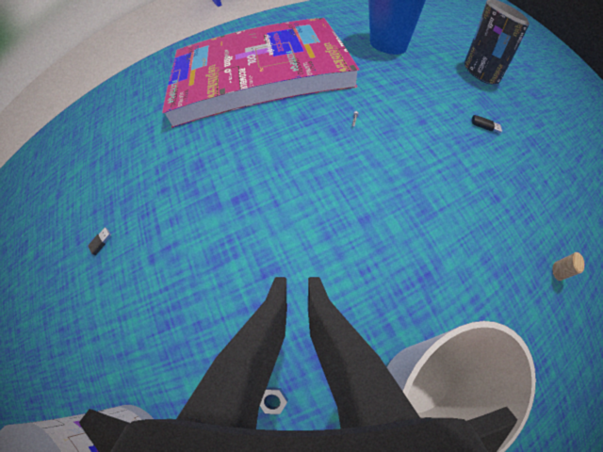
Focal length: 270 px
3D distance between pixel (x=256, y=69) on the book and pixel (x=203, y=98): 73 mm
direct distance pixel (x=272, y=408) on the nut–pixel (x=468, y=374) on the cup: 147 mm
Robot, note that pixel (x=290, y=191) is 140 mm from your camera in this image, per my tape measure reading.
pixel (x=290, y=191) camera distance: 140 mm
